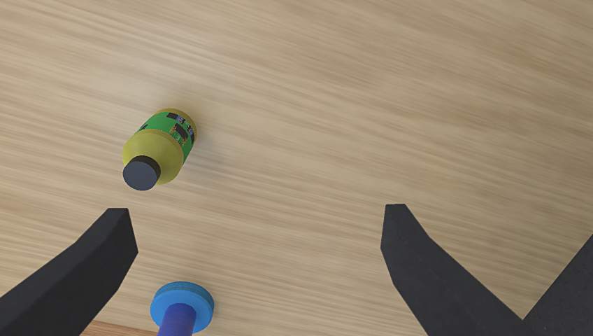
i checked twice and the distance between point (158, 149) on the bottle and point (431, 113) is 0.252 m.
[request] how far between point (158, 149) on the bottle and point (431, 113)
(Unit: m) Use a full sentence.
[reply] The segment joining point (158, 149) on the bottle and point (431, 113) has a length of 0.252 m.
